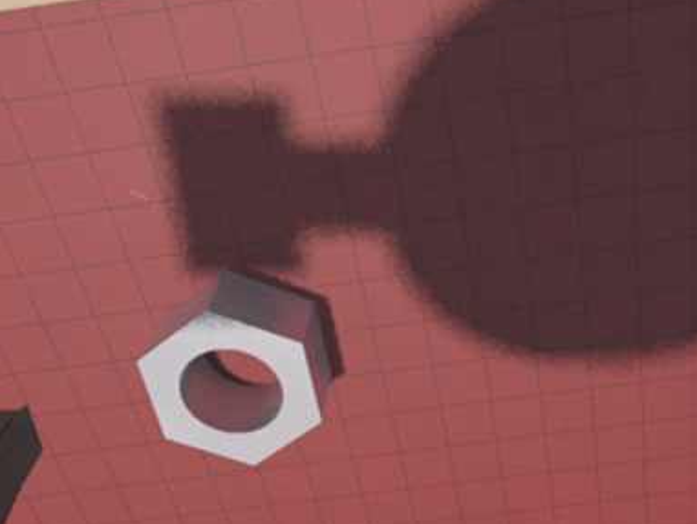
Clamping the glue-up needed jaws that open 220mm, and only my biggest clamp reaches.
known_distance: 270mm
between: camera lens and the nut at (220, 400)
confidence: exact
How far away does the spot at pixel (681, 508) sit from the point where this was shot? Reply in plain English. The camera is 286mm from the spot at pixel (681, 508).
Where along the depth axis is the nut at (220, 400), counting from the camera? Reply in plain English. The depth is 270mm.
